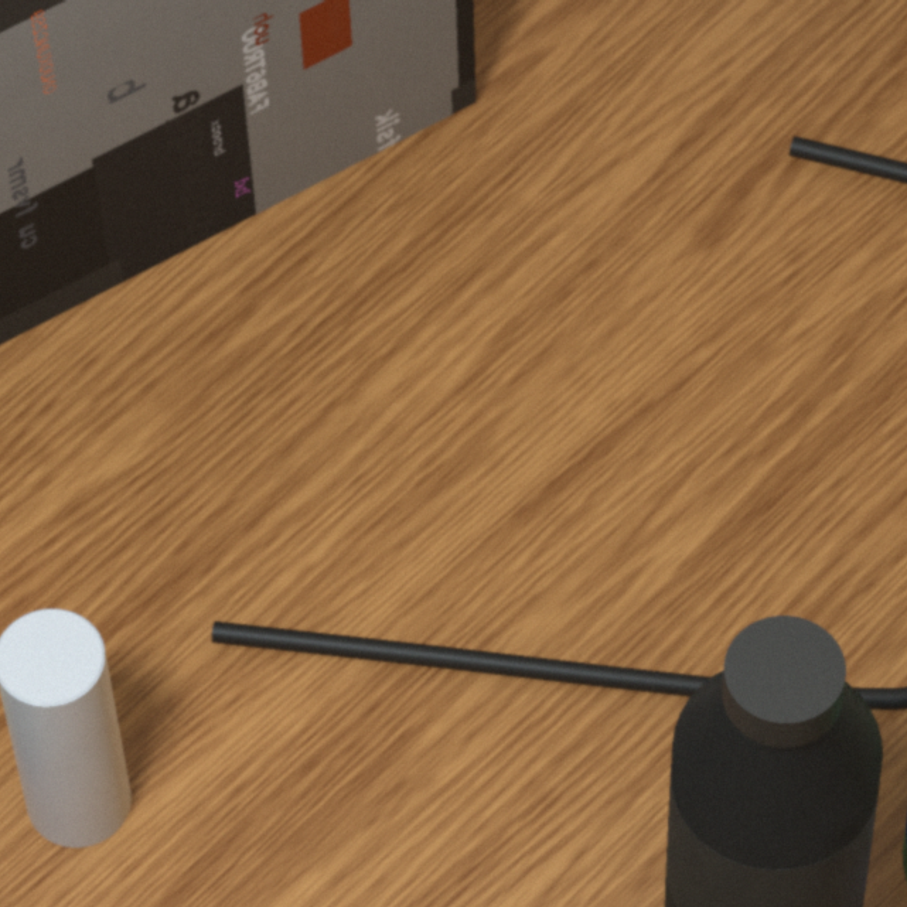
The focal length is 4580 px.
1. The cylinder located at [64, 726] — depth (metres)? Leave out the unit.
1.196
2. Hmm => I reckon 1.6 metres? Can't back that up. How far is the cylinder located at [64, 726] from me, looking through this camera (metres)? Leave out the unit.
1.196
